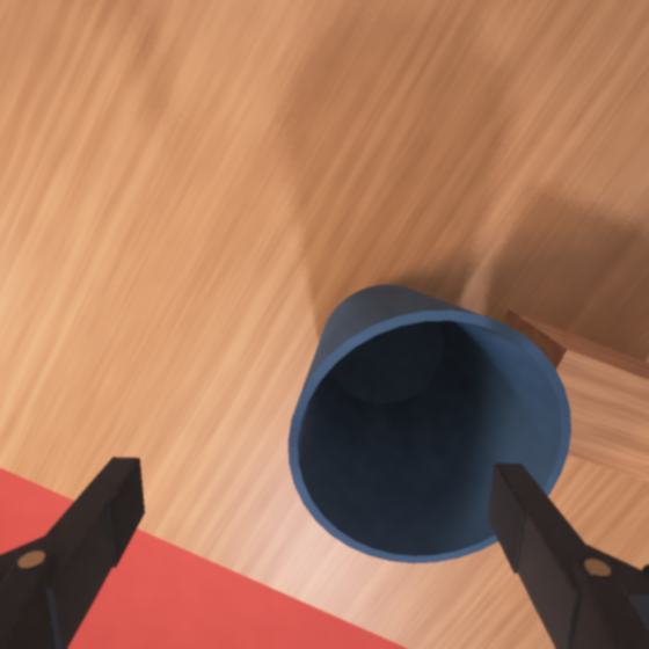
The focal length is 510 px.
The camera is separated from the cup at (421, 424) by 225 millimetres.
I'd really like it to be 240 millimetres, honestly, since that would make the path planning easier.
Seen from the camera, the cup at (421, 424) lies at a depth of 225 millimetres.
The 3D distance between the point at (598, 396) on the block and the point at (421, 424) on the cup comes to 71 millimetres.
